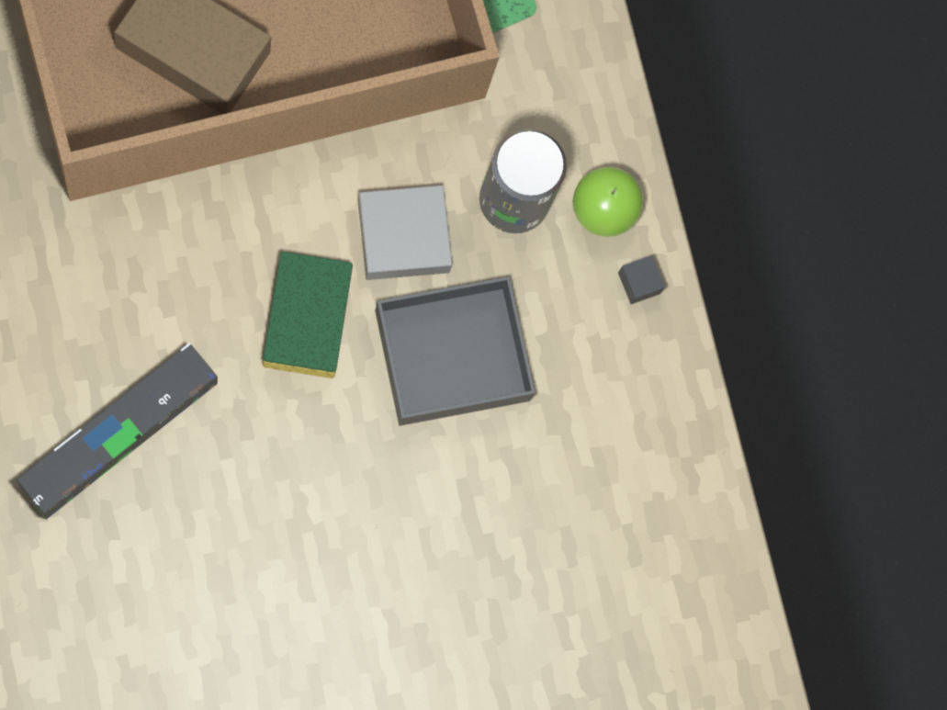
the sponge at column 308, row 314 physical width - 0.07 m.
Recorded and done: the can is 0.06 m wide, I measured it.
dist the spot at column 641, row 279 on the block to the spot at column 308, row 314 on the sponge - 0.29 m.
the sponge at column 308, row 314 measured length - 0.1 m.
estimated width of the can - 0.06 m.
